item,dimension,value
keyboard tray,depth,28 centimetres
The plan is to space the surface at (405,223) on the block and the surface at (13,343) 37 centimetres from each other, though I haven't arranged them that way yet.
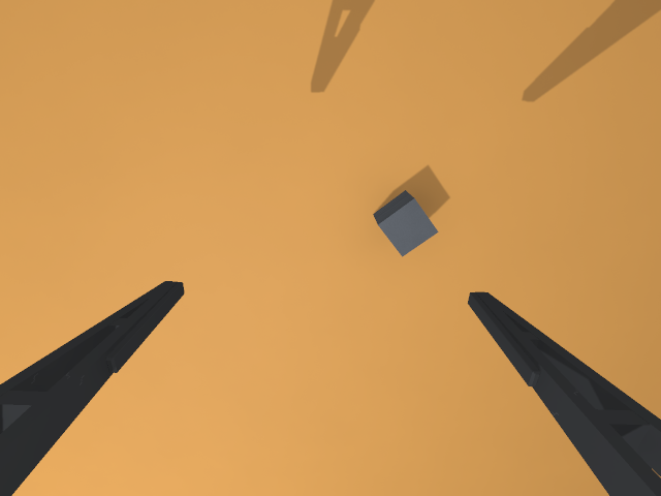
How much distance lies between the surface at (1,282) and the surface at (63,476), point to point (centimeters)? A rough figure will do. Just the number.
20
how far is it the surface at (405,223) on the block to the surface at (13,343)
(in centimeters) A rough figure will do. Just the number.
31
